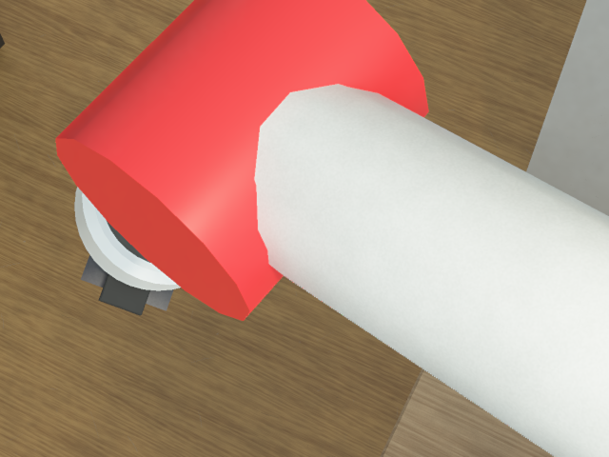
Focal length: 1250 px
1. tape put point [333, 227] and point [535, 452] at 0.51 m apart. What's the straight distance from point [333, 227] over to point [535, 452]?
0.51 m
